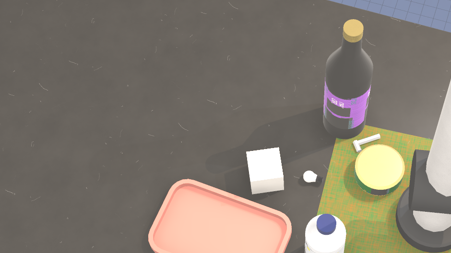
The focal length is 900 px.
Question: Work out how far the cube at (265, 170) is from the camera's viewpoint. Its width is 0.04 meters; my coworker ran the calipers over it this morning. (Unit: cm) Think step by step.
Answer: Physical size ≈ 4.0 cm (as stated)
Endpoints: (249, 173), (281, 168)
Size in the image = √((281 - 249)² + (173 - 168)²) = 32 px
Depth = focal length · physical size / size in the image = 900 · 4.0 / 32 = 112.5 cm
